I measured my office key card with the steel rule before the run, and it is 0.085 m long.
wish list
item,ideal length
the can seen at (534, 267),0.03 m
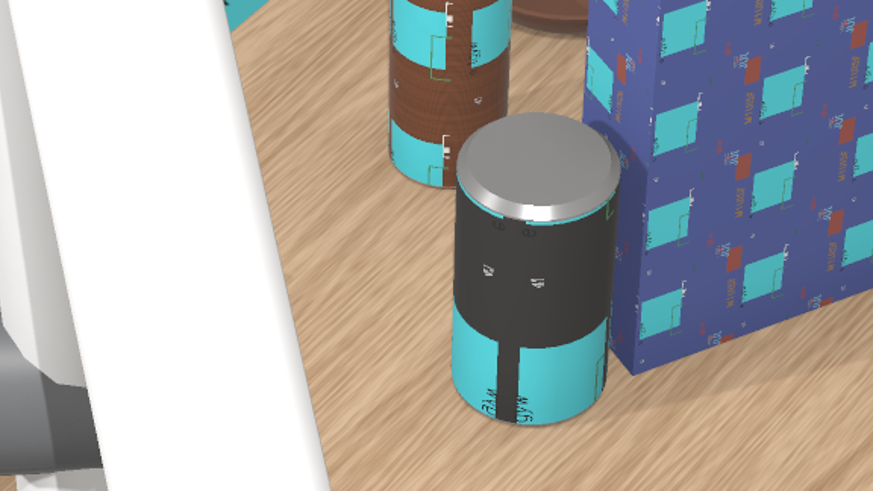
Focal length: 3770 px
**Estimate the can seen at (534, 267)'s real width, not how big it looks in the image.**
0.06 m.

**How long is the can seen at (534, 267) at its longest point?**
0.13 m.

